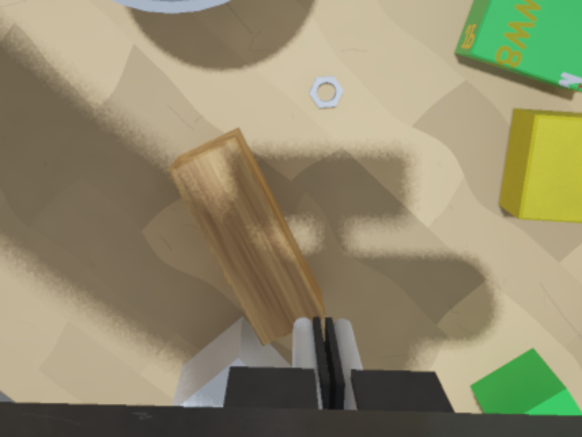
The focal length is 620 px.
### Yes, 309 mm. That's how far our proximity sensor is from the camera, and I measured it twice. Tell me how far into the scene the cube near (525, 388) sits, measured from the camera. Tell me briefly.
About 294 mm.

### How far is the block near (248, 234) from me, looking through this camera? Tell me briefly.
About 261 mm from the camera.

